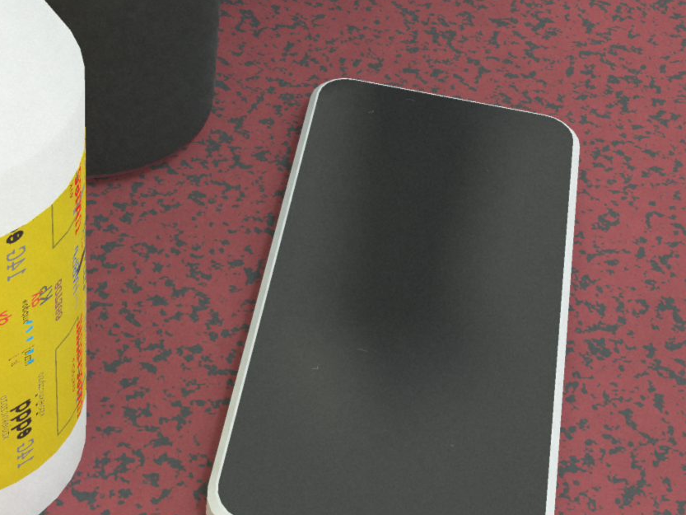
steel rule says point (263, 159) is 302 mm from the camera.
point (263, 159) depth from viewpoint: 302 mm
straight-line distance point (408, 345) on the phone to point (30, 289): 79 mm
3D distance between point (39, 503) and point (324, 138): 94 mm
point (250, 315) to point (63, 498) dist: 49 mm
